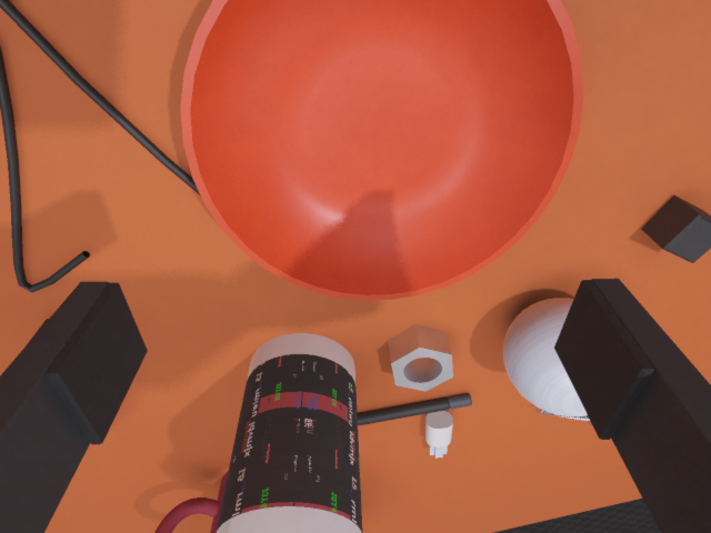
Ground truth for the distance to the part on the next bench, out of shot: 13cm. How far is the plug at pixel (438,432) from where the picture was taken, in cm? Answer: It's 28cm away.
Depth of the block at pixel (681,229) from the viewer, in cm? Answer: 18cm.
